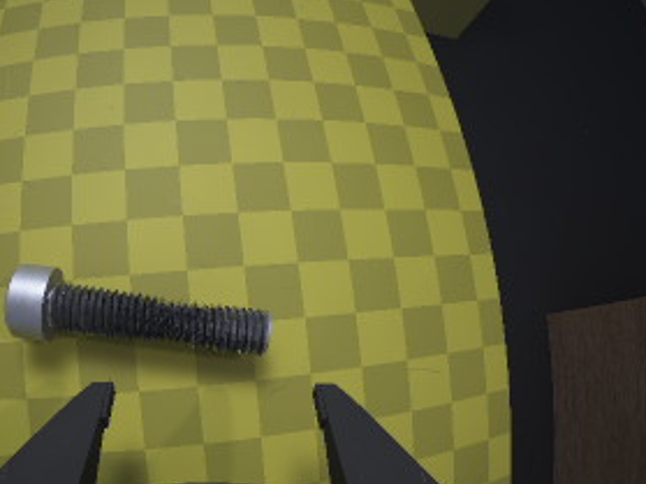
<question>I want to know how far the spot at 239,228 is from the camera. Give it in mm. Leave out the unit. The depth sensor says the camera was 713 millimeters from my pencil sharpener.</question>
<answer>196</answer>
